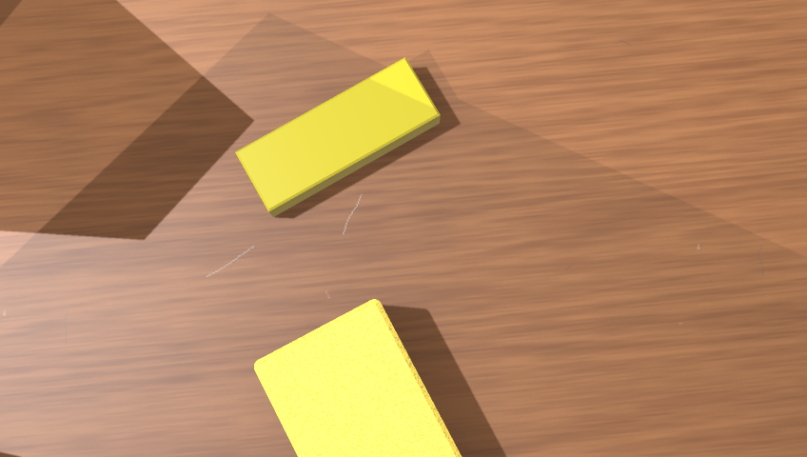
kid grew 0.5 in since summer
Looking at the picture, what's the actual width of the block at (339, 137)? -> About 1.3 in.
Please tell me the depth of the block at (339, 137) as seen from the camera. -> About 15.6 in.
